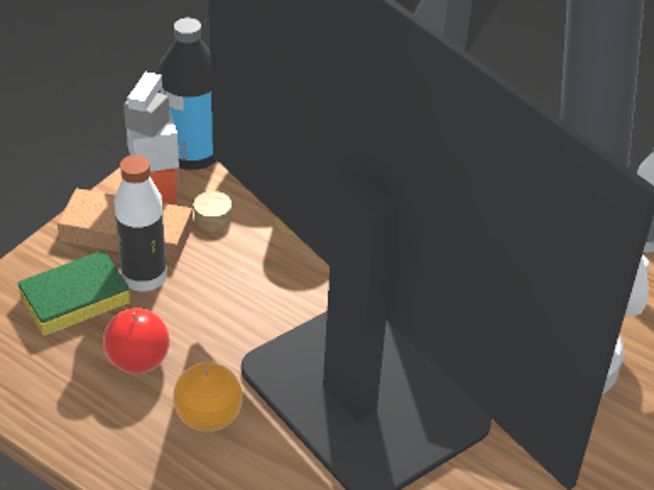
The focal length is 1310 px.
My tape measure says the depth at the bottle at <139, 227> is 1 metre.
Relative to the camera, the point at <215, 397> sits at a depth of 0.9 metres.
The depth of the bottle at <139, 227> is 1 metre.
